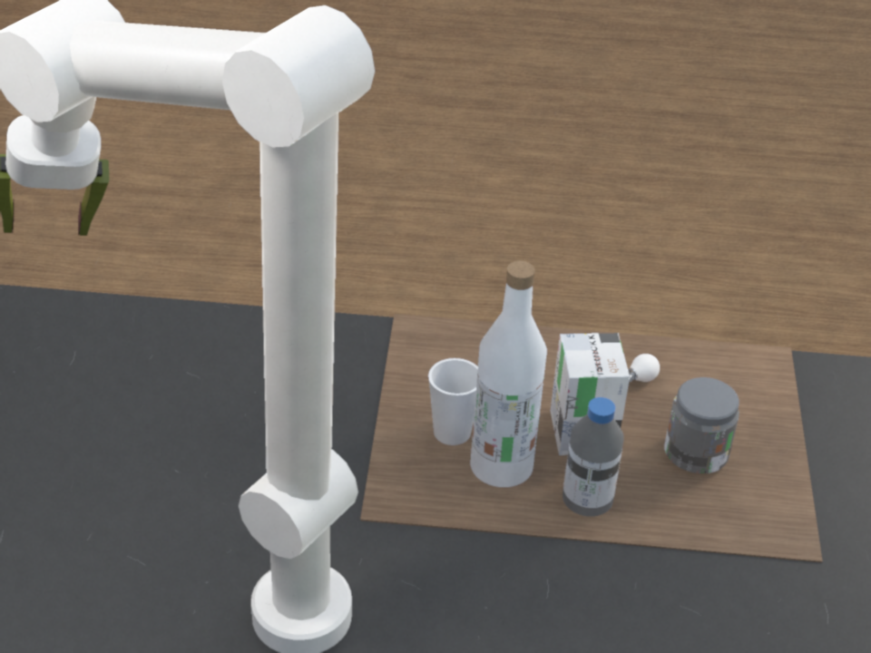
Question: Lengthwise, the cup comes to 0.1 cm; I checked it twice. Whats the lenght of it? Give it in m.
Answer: I think there's been a mix-up: it looks like 0.1 m, not 0.1 cm.

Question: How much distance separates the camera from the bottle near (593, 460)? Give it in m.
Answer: 1.69 m

